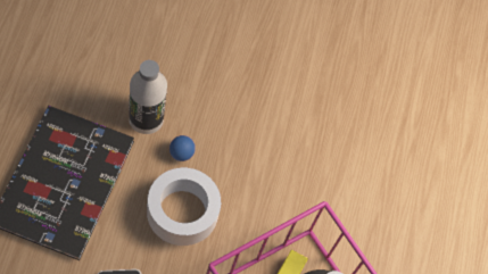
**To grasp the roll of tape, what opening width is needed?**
Approx. 11 cm.

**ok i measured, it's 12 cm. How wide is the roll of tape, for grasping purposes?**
12 cm.

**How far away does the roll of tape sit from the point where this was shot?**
Approx. 156 cm.

